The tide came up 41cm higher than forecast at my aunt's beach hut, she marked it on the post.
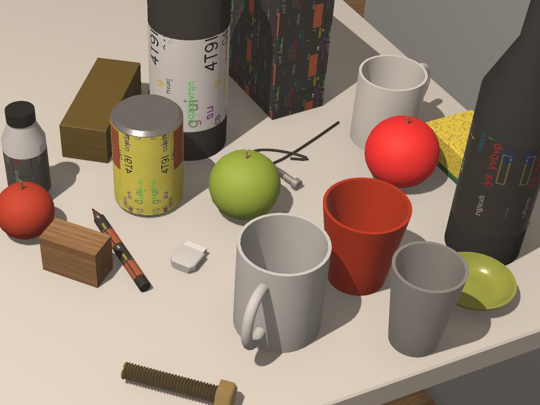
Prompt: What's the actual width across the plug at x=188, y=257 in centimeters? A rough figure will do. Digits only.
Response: 3

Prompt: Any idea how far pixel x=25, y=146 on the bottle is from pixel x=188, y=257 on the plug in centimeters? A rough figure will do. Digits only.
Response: 20

